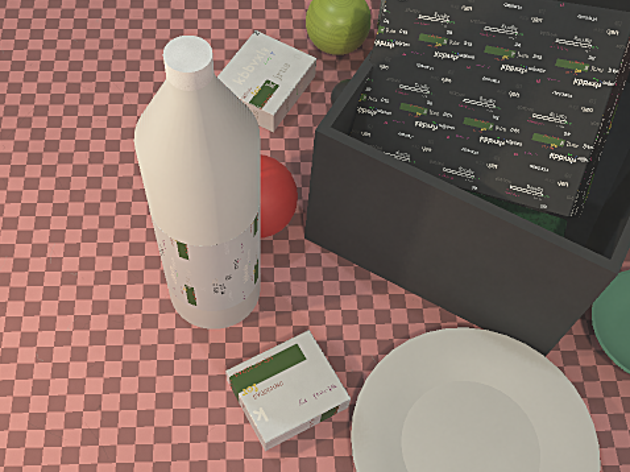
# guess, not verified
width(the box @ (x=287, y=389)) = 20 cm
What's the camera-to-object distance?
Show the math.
Physical size ≈ 8.6 cm
Endpoints: (244, 411), (330, 366)
Apparent size = √((330 − 244)² + (411 − 366)²) = 97 px
Focal length ≈ 770 px
Distance from the camera = focal length × physical size ÷ apparent size = 770 × 8.6 ÷ 97 = 68.3 cm
